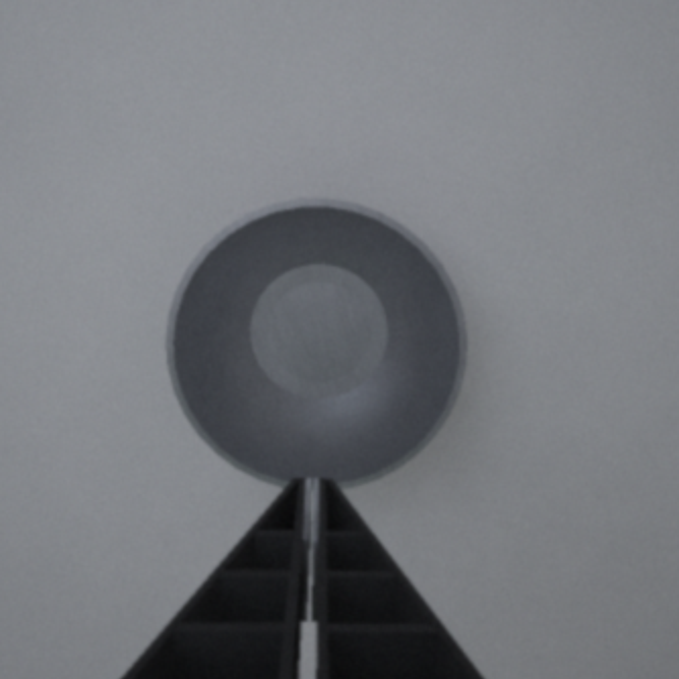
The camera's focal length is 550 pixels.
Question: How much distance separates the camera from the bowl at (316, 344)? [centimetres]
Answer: Approx. 25.5cm.

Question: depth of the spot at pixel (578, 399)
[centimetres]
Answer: Approx. 26.6cm.

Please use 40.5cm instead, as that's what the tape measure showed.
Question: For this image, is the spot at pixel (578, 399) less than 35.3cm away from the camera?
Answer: No.

